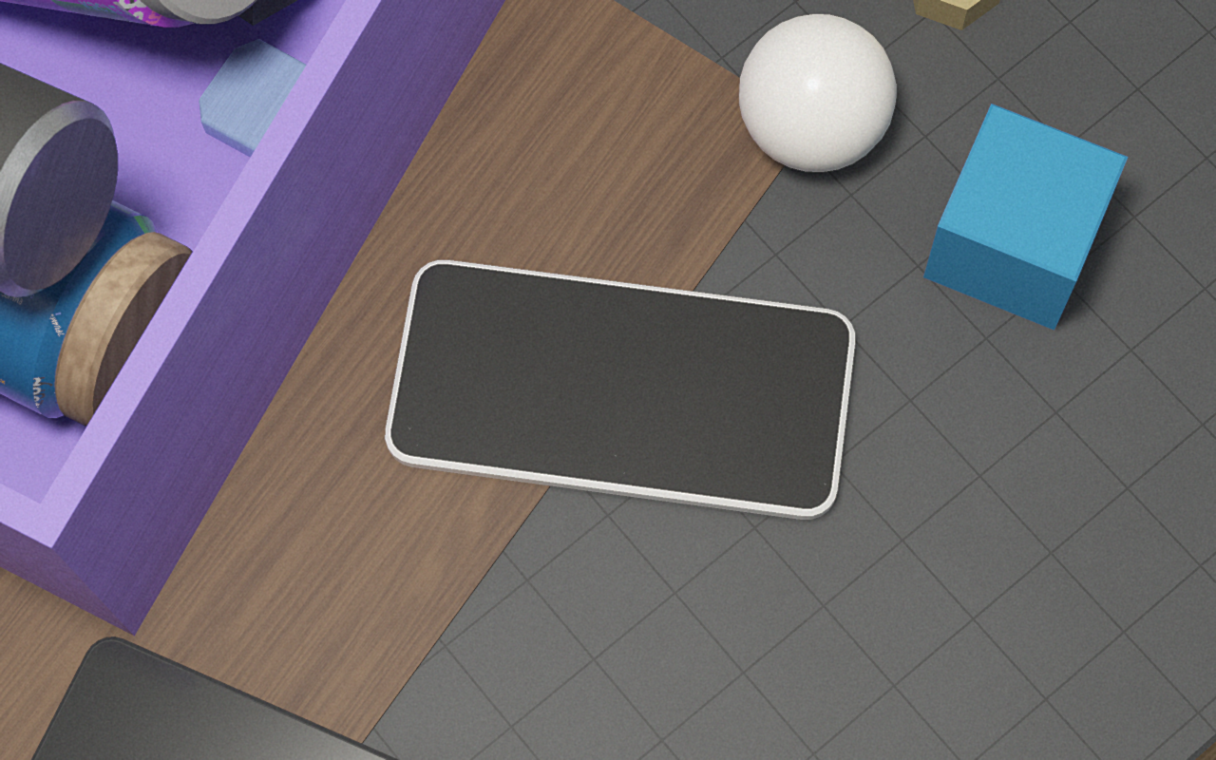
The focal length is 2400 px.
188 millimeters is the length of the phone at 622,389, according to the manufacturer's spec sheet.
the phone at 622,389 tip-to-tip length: 188 millimeters
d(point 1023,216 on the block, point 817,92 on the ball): 98 millimeters
